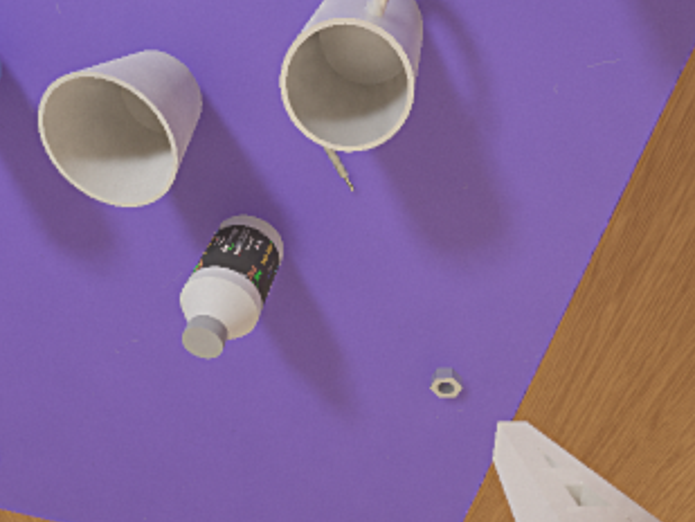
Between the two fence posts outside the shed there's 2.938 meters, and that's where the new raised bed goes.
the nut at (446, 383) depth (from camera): 0.569 meters
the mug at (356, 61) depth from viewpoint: 0.398 meters
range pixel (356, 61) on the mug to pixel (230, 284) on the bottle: 0.176 meters
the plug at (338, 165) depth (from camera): 0.442 meters
